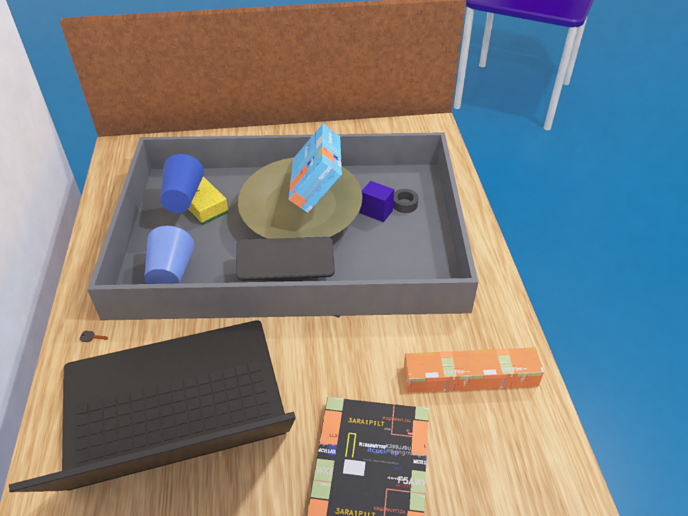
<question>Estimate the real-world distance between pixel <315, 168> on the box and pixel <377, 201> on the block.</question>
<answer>16.9 centimetres</answer>
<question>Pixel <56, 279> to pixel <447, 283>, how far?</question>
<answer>81.4 centimetres</answer>
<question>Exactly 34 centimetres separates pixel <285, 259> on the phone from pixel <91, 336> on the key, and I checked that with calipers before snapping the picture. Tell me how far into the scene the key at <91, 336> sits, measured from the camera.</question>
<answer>104.7 centimetres</answer>
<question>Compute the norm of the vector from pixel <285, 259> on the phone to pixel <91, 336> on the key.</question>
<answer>34 centimetres</answer>
